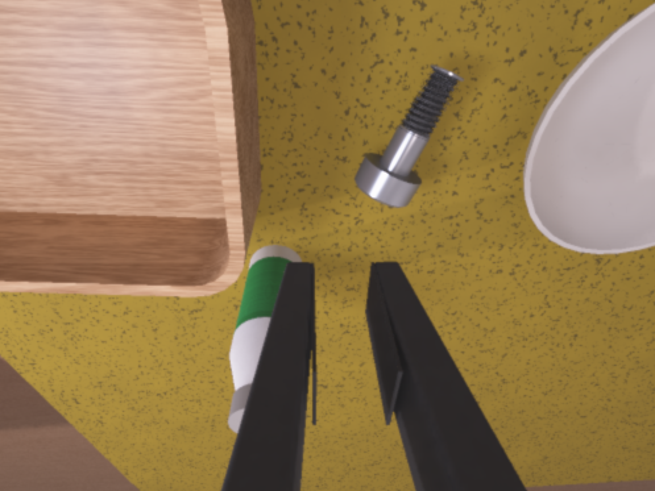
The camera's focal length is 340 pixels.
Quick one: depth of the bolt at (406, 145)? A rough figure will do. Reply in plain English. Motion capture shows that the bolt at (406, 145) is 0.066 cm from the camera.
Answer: I think there's been a mix-up: it looks like 19 cm, not 0.066 cm.
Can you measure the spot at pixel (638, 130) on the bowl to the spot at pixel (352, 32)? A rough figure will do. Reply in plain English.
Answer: 19 cm or so.
